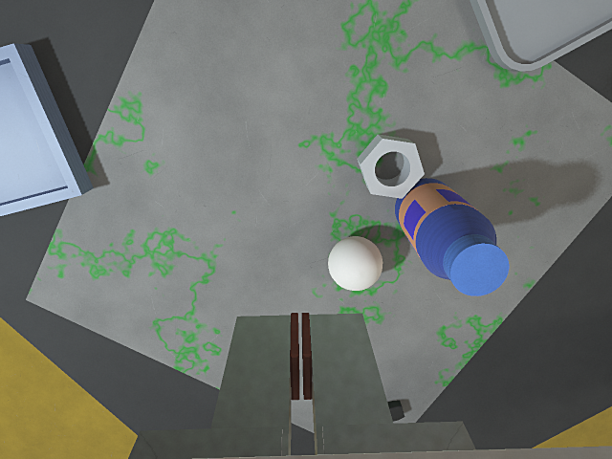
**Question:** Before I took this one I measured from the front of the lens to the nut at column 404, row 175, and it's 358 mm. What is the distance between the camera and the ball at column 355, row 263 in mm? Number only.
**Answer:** 353

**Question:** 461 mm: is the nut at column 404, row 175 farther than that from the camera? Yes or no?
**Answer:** no

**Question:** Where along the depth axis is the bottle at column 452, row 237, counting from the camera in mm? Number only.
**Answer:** 278

